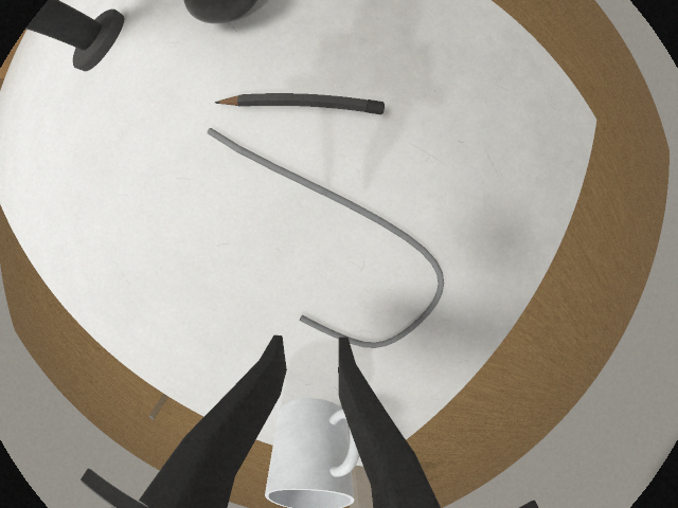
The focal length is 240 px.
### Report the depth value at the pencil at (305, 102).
It's roughly 15 cm from the lens.

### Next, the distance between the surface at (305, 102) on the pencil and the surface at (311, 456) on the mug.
The distance is about 29 cm.

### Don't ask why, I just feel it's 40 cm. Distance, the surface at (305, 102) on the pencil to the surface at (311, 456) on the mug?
approx 29 cm

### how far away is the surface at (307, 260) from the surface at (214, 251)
My estimate is 8 cm.

